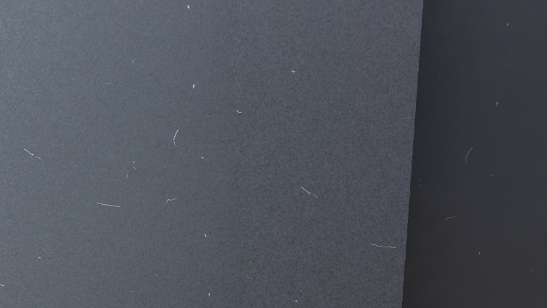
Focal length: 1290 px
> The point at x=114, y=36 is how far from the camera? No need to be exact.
0.42 m.
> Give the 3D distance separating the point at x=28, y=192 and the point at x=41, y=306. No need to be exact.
0.06 m.
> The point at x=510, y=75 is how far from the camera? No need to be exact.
0.41 m.
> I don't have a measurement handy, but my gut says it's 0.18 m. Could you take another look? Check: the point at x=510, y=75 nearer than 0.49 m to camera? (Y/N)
Y.
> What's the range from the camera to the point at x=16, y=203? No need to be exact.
0.47 m.
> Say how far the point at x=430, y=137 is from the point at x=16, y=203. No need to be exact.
0.15 m.
